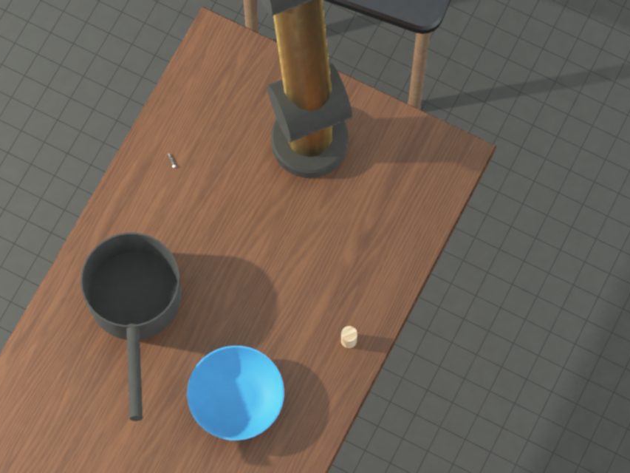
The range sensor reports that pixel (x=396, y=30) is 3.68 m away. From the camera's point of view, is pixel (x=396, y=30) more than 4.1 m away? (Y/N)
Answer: N
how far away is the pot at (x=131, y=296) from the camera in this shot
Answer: Around 2.9 m
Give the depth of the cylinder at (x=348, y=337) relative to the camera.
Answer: Around 2.85 m
